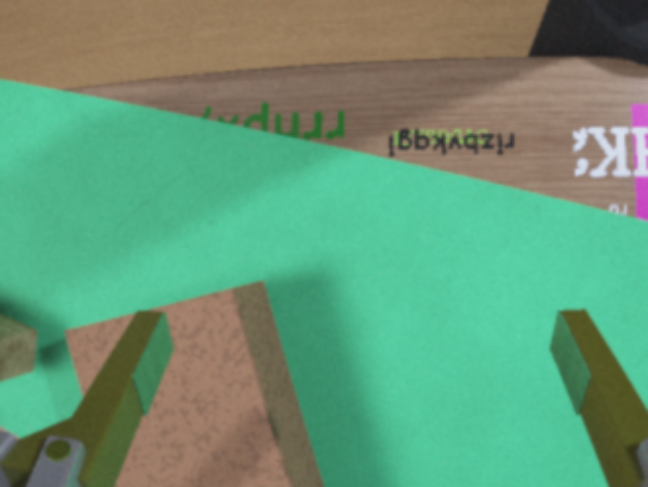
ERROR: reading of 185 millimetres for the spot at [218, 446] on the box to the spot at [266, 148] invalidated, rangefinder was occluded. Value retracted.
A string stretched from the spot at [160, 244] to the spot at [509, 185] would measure 173 millimetres.
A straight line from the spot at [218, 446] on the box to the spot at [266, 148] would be 139 millimetres long.
